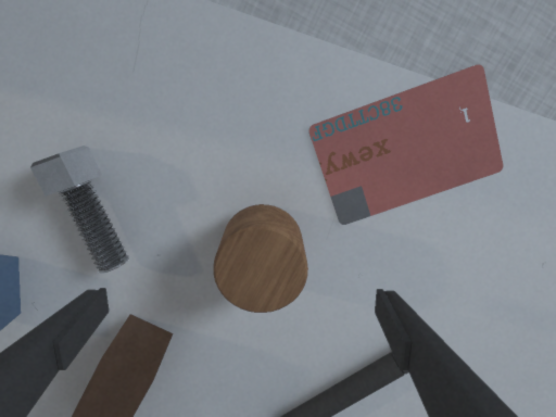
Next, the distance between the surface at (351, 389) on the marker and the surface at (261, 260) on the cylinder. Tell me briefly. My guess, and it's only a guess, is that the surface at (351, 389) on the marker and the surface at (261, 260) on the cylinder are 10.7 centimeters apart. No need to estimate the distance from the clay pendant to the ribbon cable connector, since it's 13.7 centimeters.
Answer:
About 10.4 centimeters.
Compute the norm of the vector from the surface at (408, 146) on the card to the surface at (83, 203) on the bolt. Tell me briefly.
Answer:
Estimated: 15.7 centimeters.
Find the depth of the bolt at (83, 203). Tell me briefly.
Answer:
Approximately 17.9 centimeters.
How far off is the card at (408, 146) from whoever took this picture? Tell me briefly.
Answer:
Looks like 19.1 centimeters.
